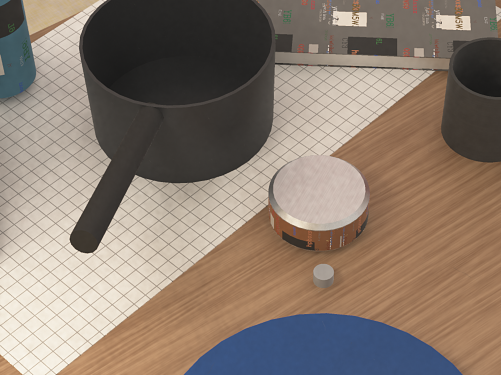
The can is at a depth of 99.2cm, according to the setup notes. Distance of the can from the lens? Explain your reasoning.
Distance from the camera ≈ 99.2 cm (given)
Answer: 99.2 cm
